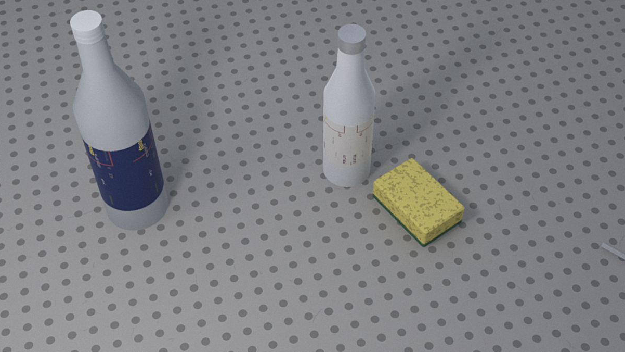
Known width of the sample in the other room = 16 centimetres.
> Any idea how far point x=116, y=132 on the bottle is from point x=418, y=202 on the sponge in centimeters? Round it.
36
